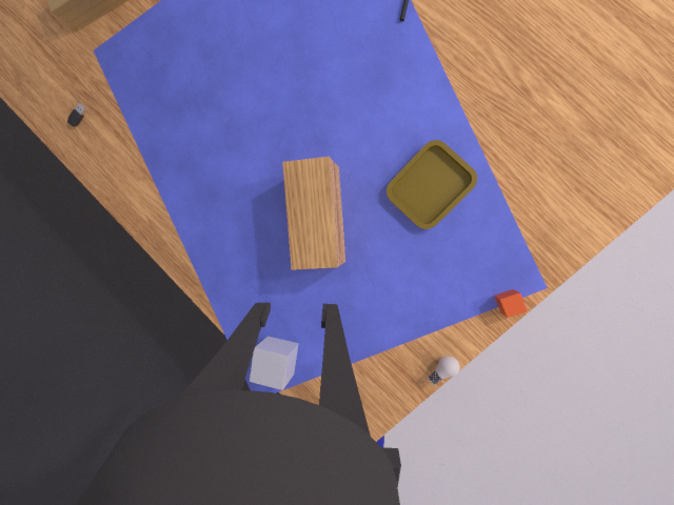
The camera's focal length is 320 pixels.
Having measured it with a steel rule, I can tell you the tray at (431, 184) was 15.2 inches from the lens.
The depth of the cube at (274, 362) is 15.6 inches.
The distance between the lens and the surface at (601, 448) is 42 inches.
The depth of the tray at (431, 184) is 15.2 inches.
